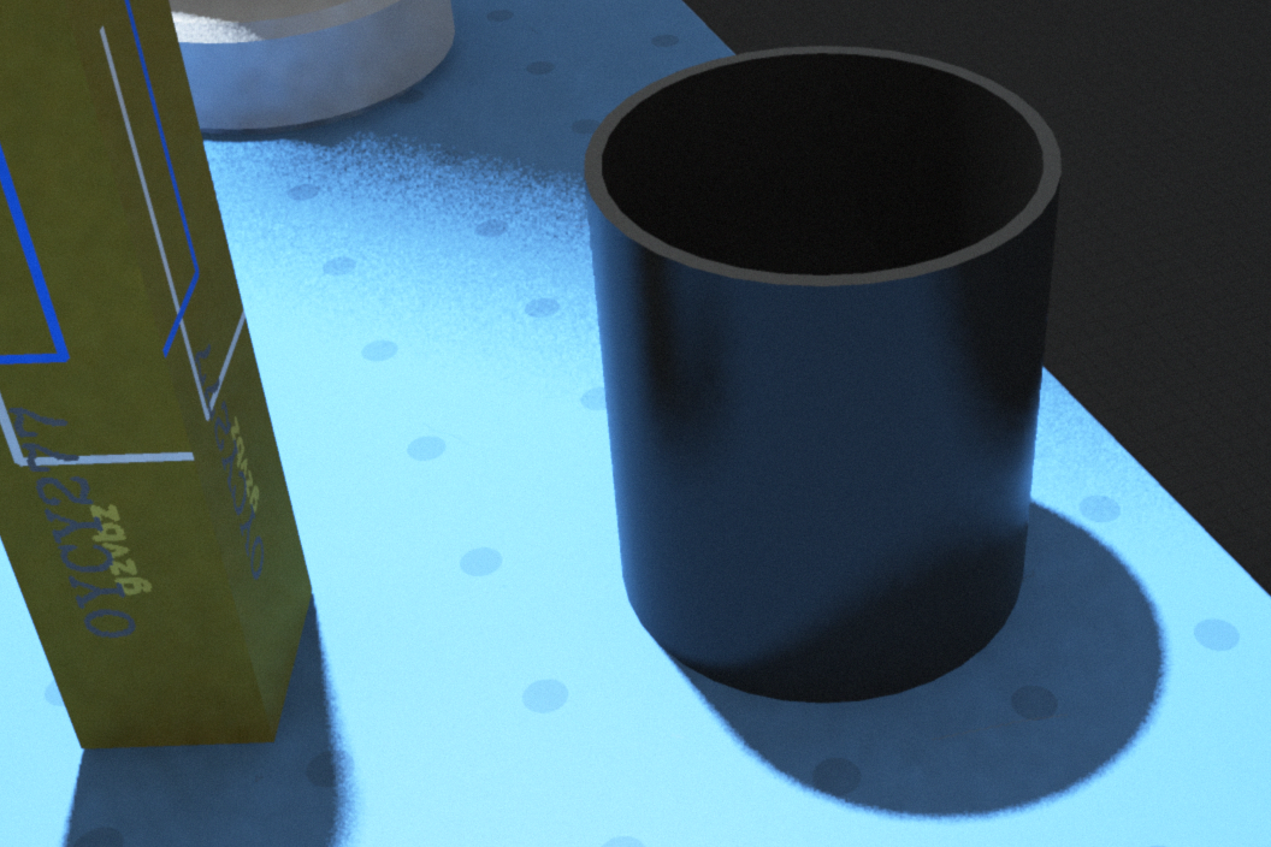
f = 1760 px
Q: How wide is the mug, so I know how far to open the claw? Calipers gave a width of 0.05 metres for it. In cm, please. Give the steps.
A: True span ≈ 5.0 cm (from the question)
So the width is 5.0 cm.
